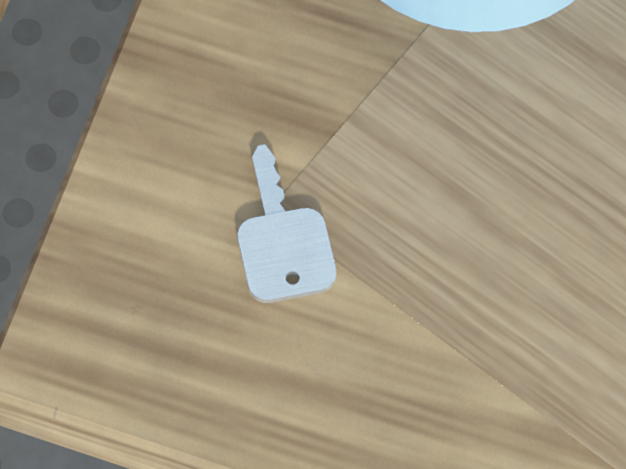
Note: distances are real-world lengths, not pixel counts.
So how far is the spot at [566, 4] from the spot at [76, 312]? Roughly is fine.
Roughly 0.17 metres.
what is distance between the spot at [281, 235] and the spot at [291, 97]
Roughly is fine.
Around 0.04 metres, point to point.
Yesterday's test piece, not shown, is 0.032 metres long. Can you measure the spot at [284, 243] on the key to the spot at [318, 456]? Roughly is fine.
0.06 metres or so.
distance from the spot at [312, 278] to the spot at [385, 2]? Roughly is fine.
My estimate is 0.09 metres.
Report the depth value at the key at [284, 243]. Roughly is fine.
Somewhere near 0.68 metres.
